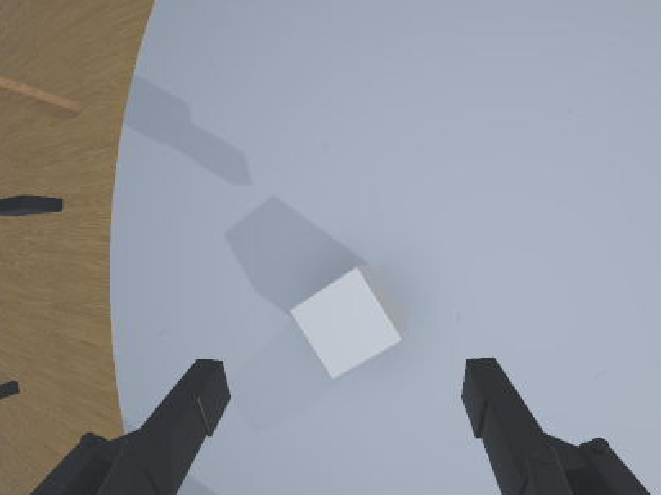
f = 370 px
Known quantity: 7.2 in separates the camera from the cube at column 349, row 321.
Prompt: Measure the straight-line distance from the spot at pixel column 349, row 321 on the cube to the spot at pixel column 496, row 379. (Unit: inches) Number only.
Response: 3.6

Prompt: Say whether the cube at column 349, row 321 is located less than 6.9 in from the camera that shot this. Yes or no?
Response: No

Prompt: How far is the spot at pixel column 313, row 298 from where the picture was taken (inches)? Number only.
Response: 7.4

